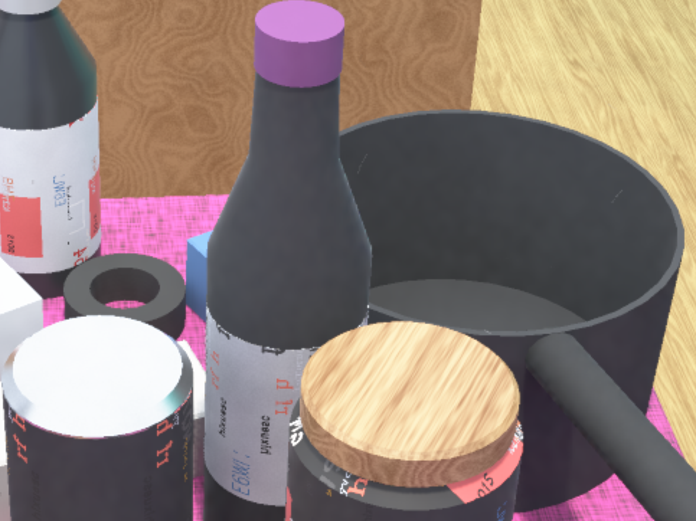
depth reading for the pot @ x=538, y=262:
88.8 cm
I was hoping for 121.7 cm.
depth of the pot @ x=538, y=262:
88.8 cm
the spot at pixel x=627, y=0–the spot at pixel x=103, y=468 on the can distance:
248.6 cm
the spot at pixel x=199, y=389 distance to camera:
77.7 cm
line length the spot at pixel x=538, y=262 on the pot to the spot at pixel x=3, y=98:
25.9 cm
